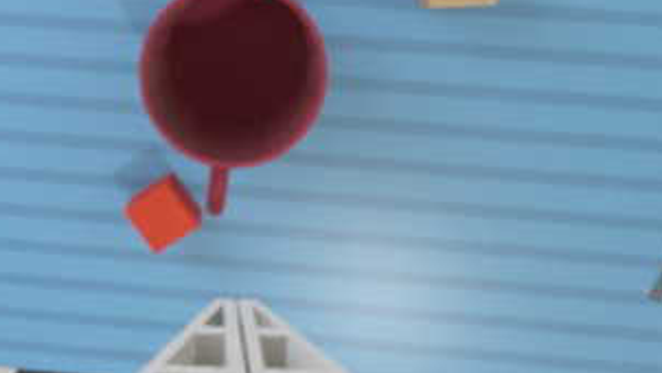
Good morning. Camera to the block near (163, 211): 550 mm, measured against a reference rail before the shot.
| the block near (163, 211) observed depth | 550 mm |
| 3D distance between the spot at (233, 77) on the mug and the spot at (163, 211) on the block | 104 mm |
